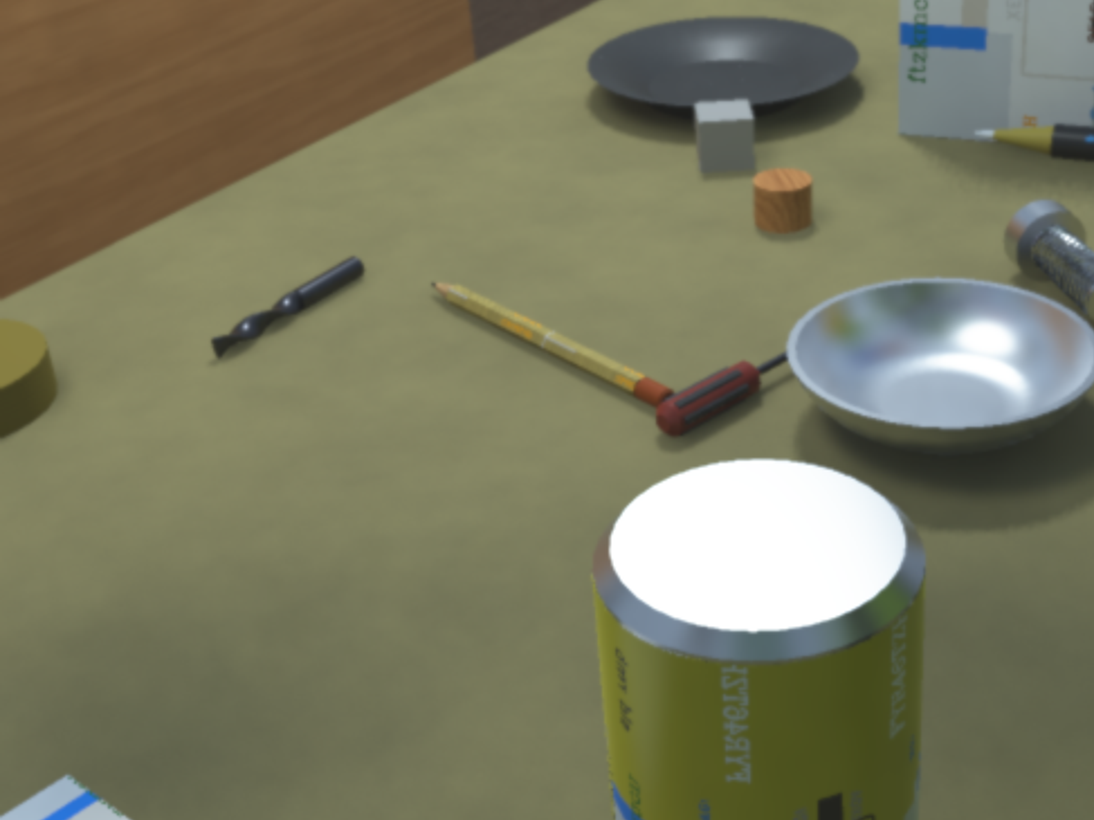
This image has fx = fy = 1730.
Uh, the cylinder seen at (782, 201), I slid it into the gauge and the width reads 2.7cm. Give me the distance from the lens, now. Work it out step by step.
True size = 2.7 cm (from the question)
Endpoints: (755, 201), (812, 201)
Apparent size = 812 - 755 = 57 px
Distance from the camera = focal length * true size / apparent size = 1730 * 2.7 / 57 = 81.9 cm
